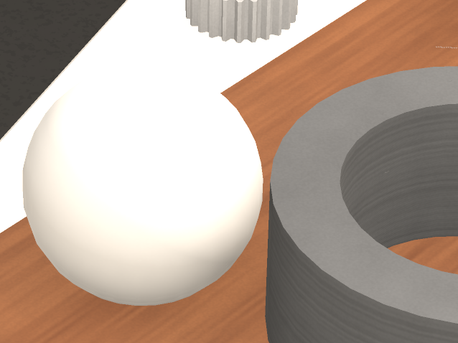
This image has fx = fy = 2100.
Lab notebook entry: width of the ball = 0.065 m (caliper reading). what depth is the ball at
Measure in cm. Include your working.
Physical size = 6.5 cm (your figure)
Edge pixels: (22, 185), (262, 185)
Size in pixels = 262 − 22 = 240 px
Distance from the camera = focal length × physical size ÷ size in pixels = 2100 × 6.5 ÷ 240 = 56.9 cm
